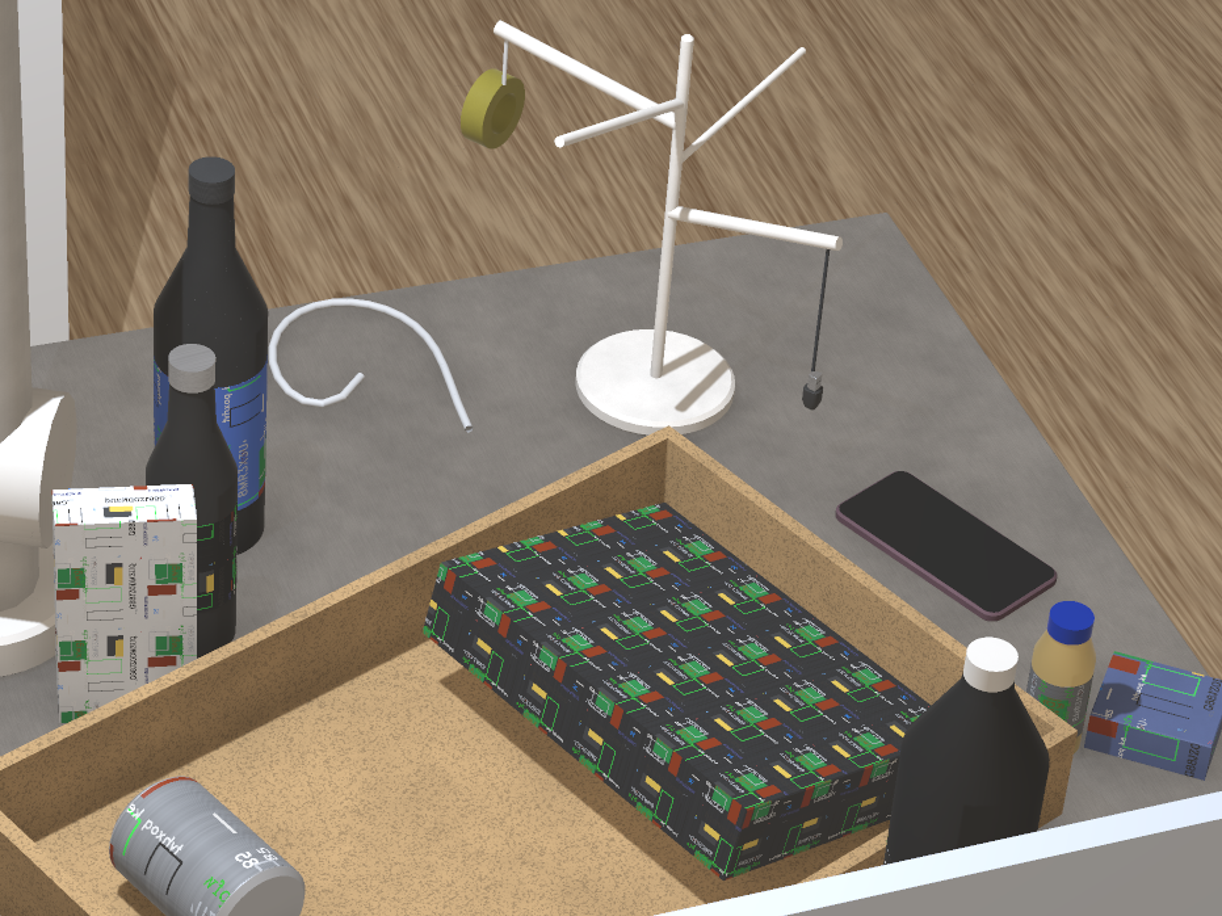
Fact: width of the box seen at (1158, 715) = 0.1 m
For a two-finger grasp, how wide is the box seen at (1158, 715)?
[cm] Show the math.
True size ≈ 10.0 cm (given)
No estimate is needed, so the answer is 10.0 cm.
